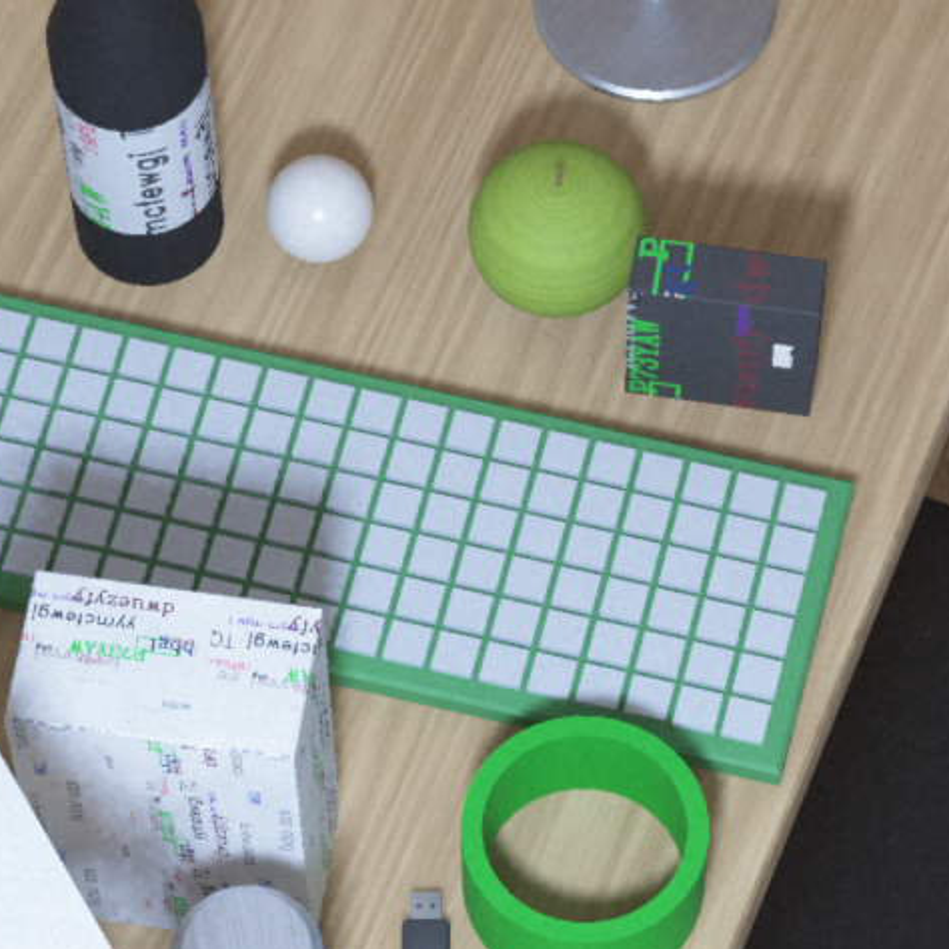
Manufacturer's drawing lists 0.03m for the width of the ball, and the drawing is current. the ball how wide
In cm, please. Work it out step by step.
Real span = 3.0 cm (given)
Answer: 3.0 cm
